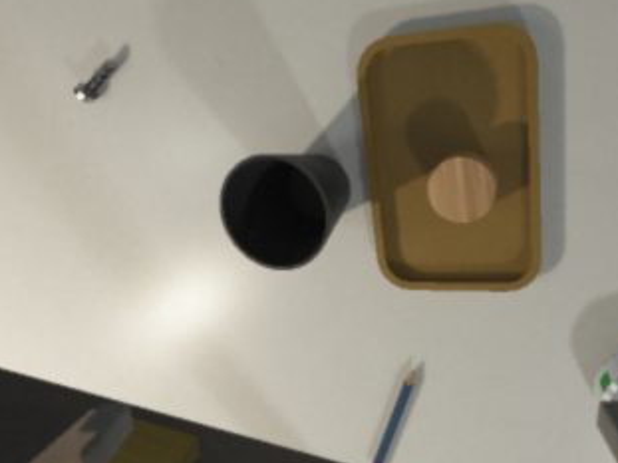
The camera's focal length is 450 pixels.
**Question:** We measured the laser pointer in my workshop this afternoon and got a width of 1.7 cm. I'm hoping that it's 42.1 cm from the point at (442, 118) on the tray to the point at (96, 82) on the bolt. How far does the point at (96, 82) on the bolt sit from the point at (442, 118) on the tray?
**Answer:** 31.6 cm

